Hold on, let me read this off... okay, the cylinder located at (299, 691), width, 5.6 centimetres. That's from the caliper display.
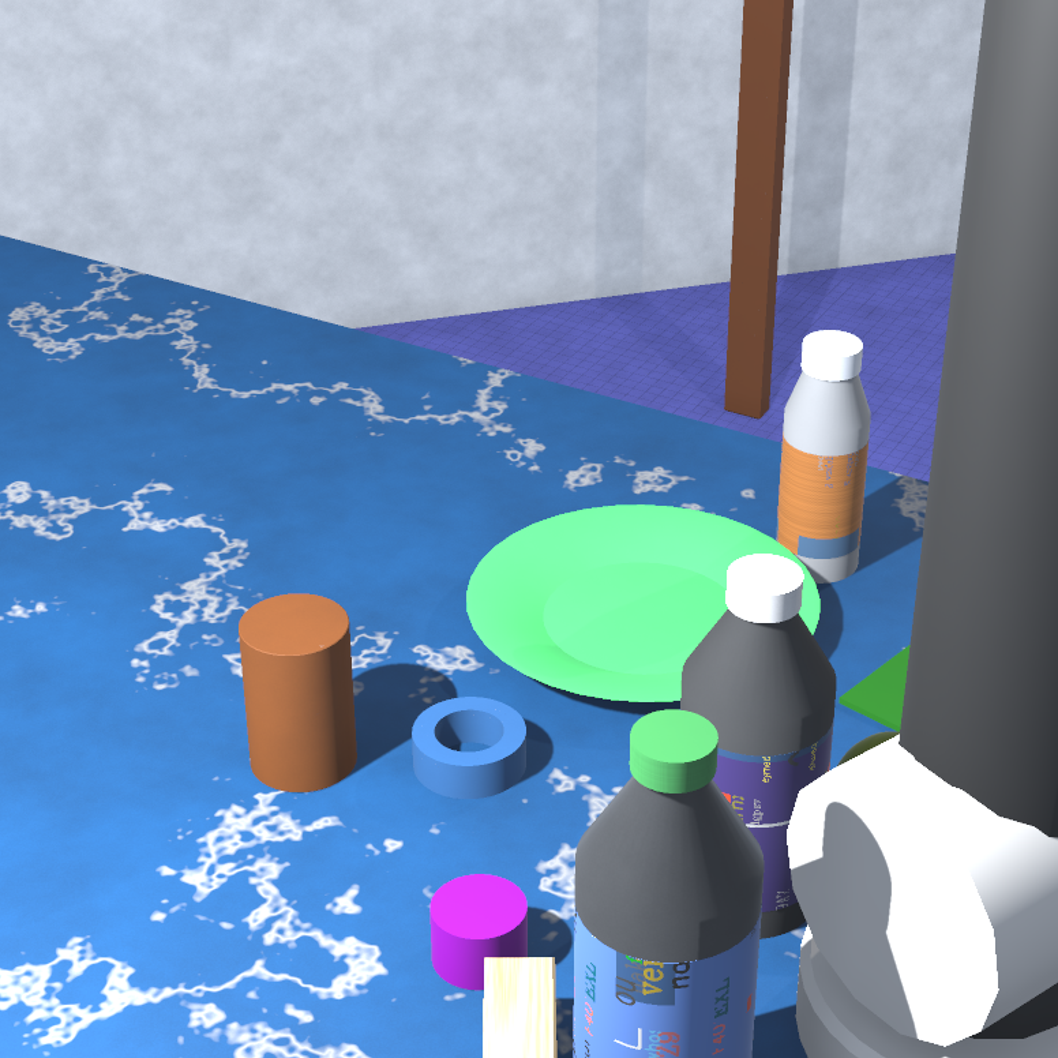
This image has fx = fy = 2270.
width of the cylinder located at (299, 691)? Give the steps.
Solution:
Real span = 5.6 cm (as stated)
So the width is 5.6 cm.
